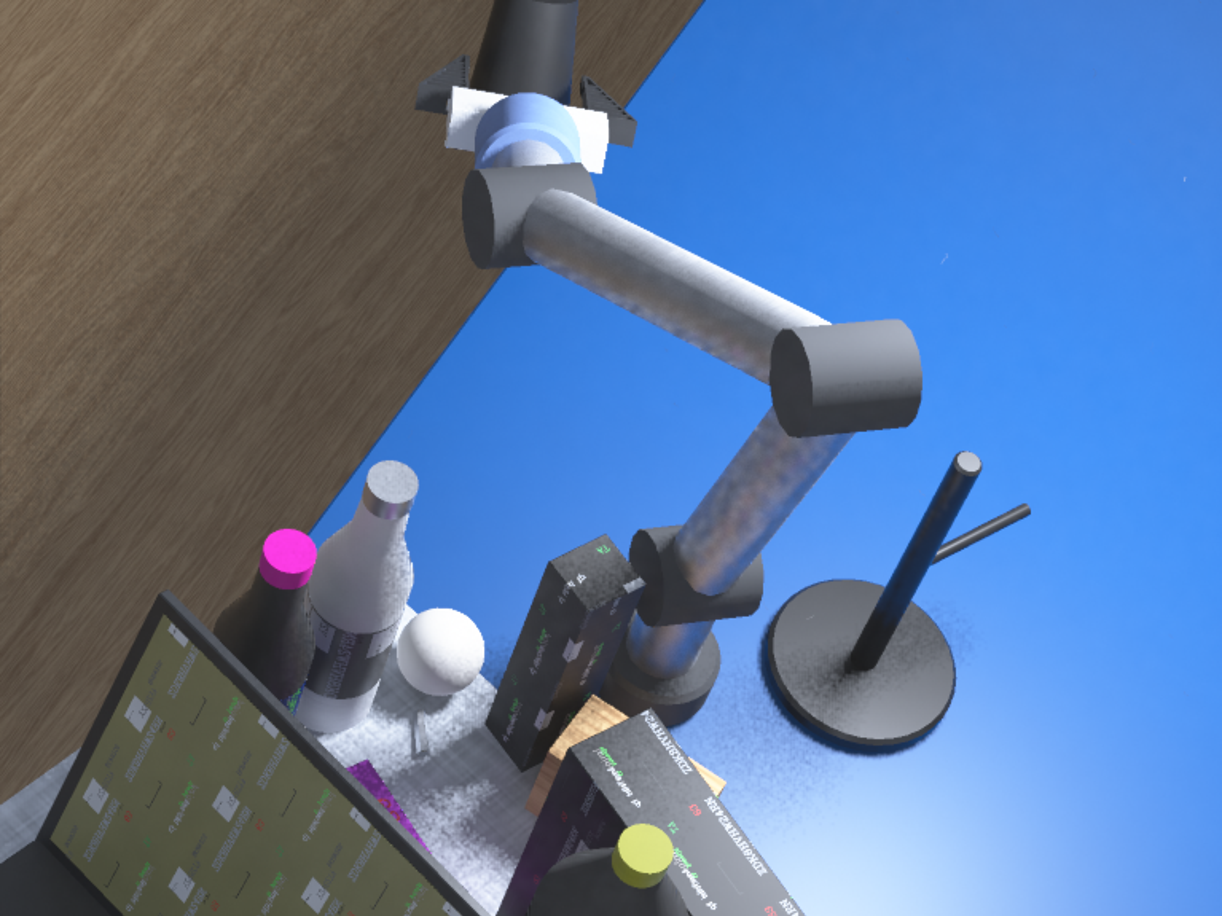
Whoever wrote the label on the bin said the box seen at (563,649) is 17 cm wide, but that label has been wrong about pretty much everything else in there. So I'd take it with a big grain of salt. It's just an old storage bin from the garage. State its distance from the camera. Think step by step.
Real size ≈ 5.8 cm
Edge pixels: (520, 634), (606, 671)
Size in the image = √((606 - 520)² + (671 - 634)²) = 94 px
Focal length ≈ 3720 px
Depth = focal length · real size / size in the image = 3720 · 5.8 / 94 = 229.5 cm
